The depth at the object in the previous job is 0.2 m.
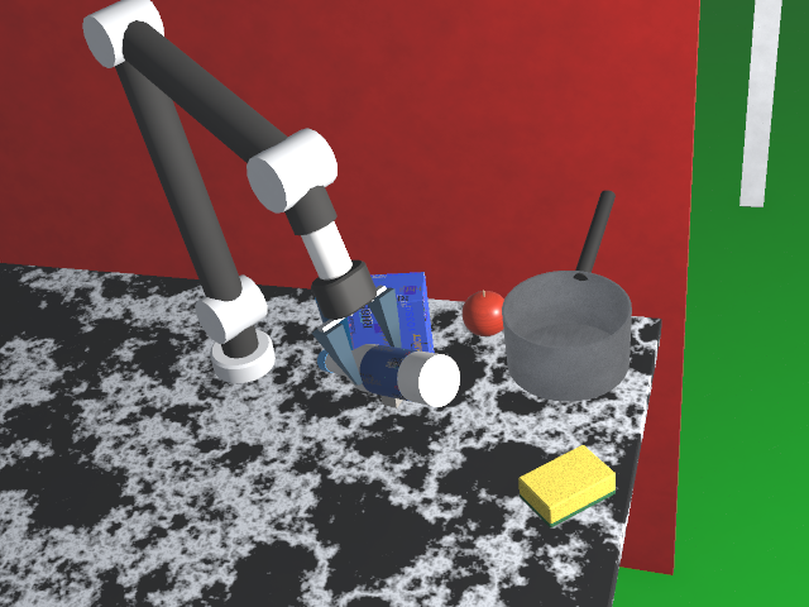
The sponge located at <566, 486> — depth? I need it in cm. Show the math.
Physical size ≈ 7.0 cm
Edges: (553, 459), (581, 510)
Apparent size = √((581 − 553)² + (510 − 459)²) = 58 px
Focal length ≈ 1160 px
Distance from the camera = focal length × physical size ÷ apparent size = 1160 × 7.0 ÷ 58 = 140.0 cm
